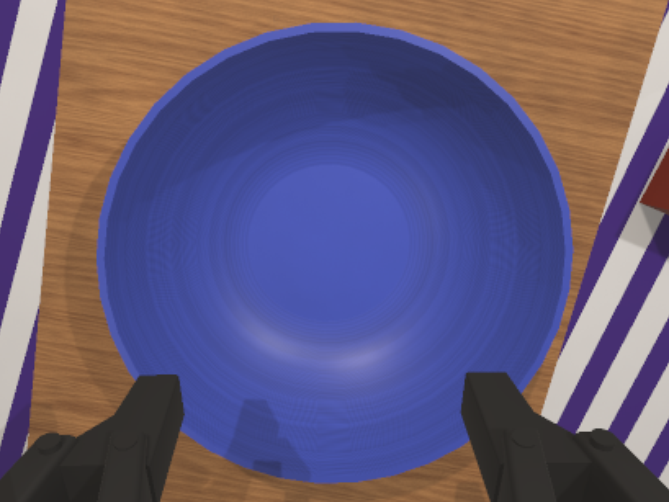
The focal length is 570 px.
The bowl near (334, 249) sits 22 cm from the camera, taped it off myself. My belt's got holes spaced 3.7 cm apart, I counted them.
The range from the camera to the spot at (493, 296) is 21 cm.
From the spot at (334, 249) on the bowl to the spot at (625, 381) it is 13 cm.
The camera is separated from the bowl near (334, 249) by 22 cm.
